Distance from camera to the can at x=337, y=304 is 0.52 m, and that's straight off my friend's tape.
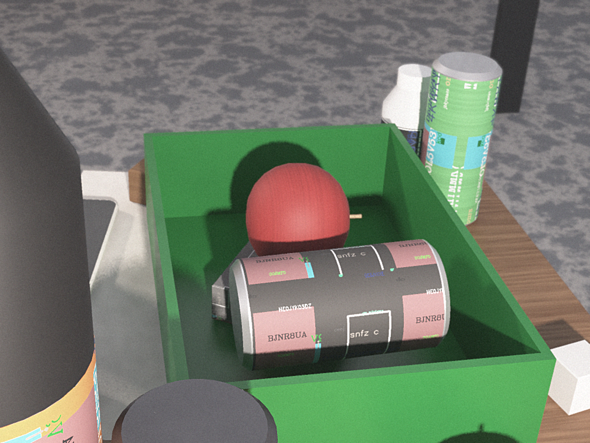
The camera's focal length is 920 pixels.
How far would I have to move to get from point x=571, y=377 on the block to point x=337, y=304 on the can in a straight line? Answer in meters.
0.153 m

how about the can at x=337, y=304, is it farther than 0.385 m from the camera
yes

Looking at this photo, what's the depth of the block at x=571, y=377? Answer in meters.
0.554 m

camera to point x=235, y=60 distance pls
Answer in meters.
3.251 m

